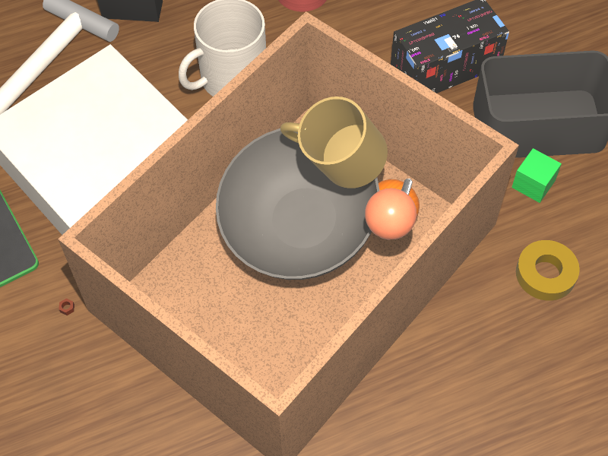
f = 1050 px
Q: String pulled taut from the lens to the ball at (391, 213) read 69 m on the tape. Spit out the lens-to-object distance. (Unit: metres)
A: Roughly 1.131 m. The 69 m figure must have the wrong number or unit.
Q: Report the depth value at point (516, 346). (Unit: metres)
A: approximately 1.206 m
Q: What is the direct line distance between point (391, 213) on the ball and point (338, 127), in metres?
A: approximately 0.151 m
